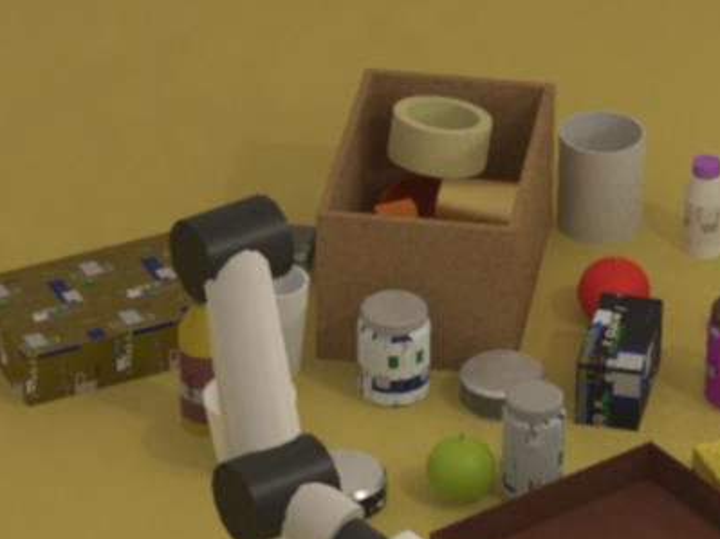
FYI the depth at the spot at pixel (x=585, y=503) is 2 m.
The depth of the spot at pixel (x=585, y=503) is 2 m.
